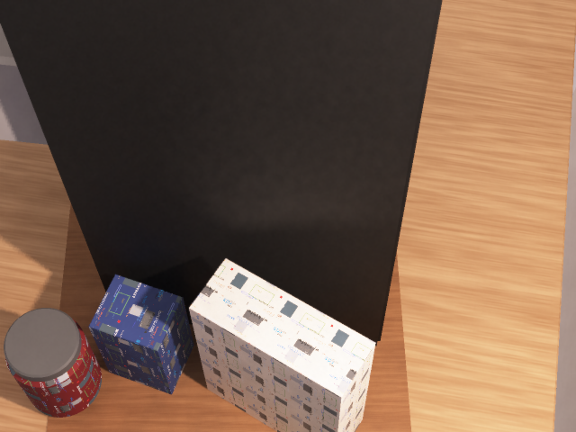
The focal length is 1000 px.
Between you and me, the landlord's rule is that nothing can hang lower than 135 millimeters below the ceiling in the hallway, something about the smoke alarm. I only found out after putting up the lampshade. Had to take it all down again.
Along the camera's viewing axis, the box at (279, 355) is 865 millimeters out.
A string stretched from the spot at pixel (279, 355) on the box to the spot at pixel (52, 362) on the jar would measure 243 millimeters.
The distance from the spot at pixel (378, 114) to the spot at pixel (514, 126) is 562 millimeters.
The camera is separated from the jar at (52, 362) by 965 millimeters.
